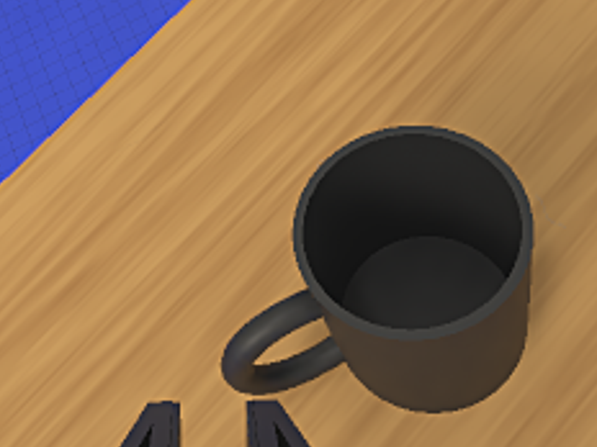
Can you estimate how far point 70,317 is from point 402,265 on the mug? 13.4 centimetres
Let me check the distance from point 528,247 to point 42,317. 20.2 centimetres
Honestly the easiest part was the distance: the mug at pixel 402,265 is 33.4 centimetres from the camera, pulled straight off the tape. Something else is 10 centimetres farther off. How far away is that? 43.4 centimetres
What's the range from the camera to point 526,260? 24.7 centimetres
